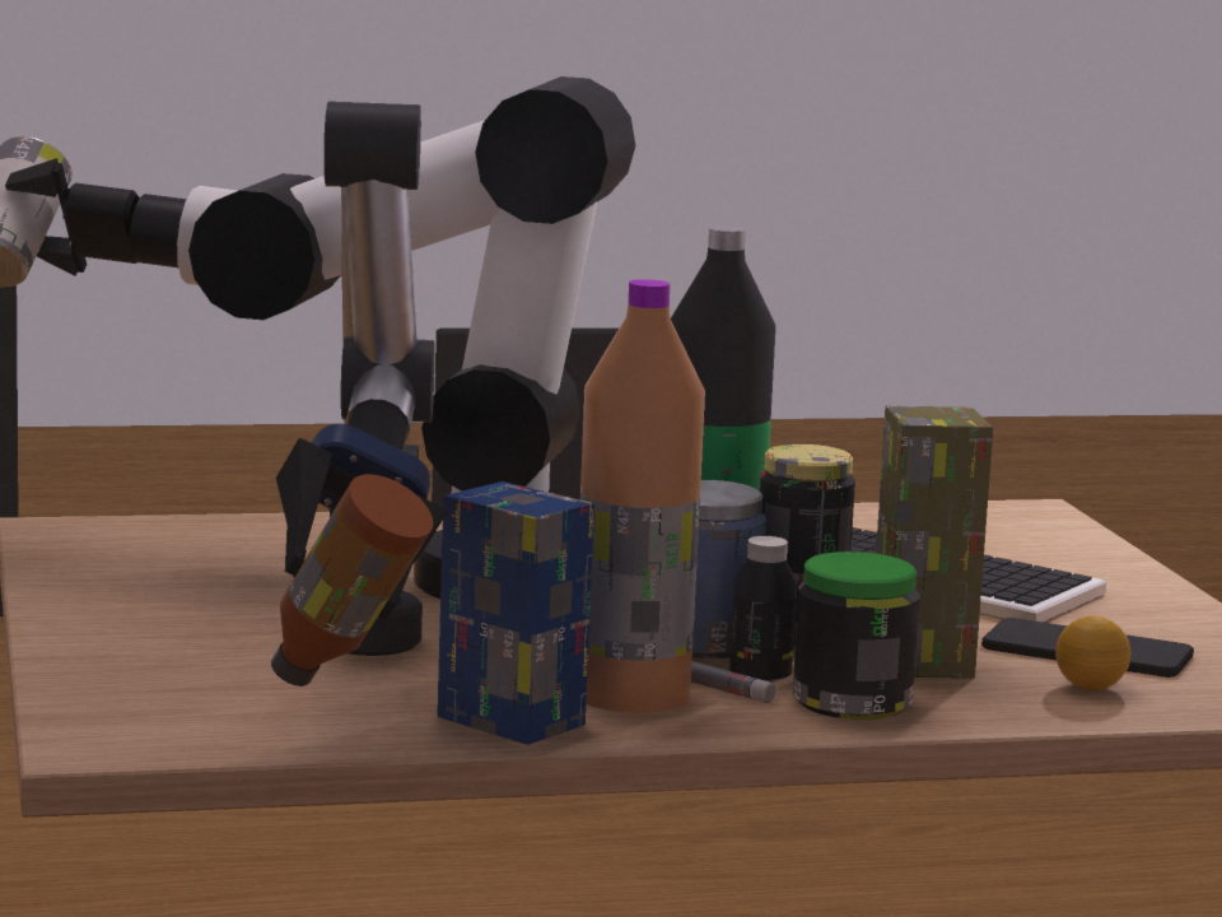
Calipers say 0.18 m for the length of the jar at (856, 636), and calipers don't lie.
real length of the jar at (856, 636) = 0.18 m.
